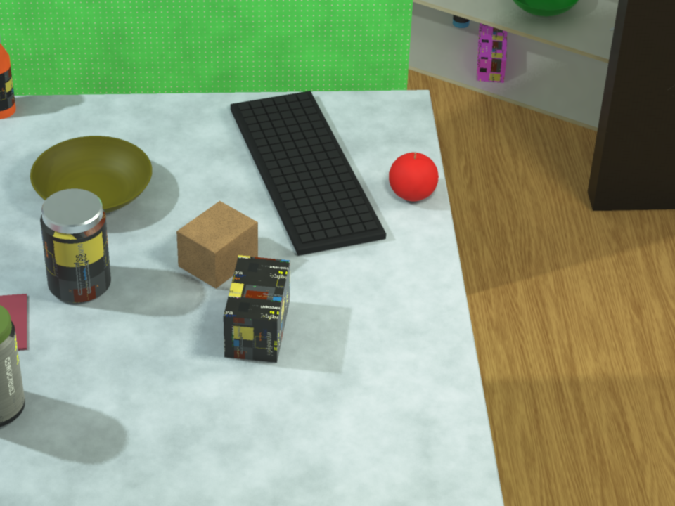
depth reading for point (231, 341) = 2.11m
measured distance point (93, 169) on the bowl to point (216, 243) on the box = 0.31m
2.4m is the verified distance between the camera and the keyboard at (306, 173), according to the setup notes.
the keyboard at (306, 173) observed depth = 2.4m
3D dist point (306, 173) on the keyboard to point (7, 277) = 0.46m
